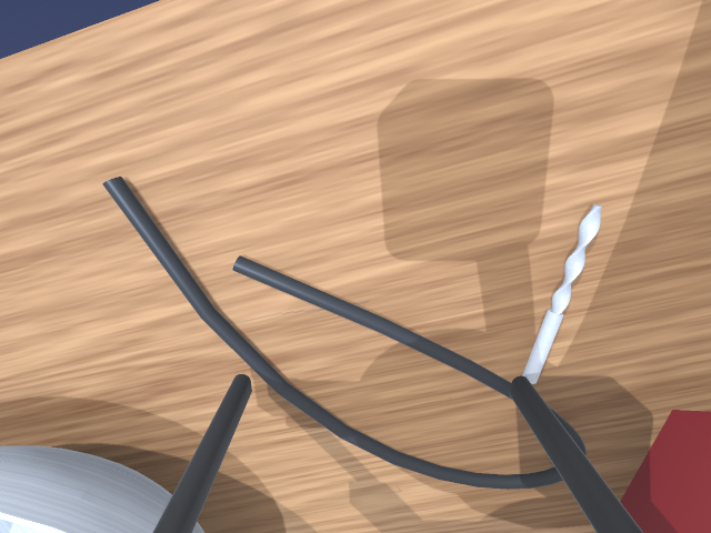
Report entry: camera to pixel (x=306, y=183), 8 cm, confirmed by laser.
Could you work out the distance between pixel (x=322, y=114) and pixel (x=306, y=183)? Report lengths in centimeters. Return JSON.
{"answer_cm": 1.7}
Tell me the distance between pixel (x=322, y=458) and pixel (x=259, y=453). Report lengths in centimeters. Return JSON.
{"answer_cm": 2.4}
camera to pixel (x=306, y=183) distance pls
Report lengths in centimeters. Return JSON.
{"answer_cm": 8}
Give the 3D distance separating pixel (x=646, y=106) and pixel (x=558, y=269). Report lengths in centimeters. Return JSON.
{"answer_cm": 4.2}
